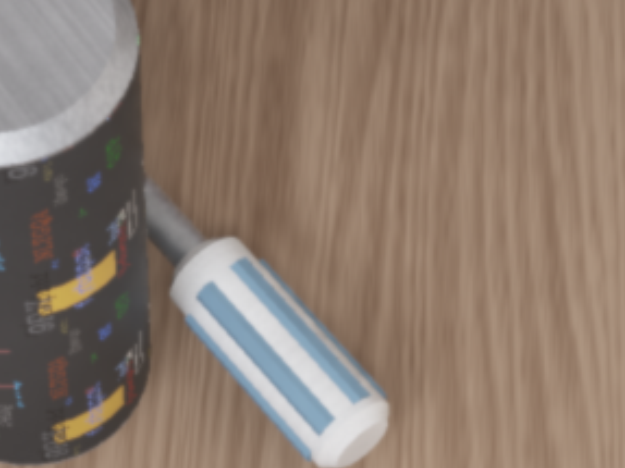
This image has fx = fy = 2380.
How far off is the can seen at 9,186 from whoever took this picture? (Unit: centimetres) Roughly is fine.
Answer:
Close to 42cm.
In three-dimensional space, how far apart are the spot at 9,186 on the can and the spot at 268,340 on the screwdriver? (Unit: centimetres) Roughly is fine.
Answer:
Around 12cm, point to point.
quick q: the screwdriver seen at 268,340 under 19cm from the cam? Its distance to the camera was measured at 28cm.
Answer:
no
